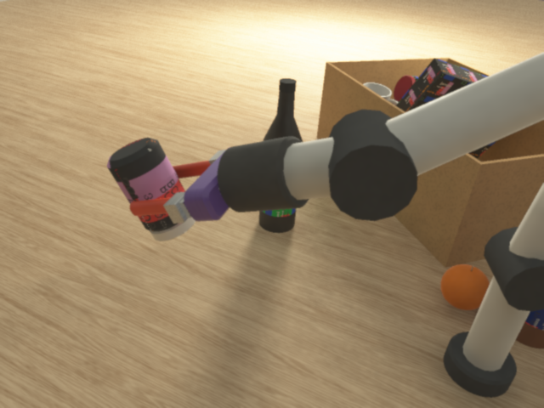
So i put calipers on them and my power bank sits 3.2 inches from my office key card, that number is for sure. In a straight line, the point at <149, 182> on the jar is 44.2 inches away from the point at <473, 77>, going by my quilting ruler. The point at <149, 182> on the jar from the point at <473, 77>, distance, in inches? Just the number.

44.2

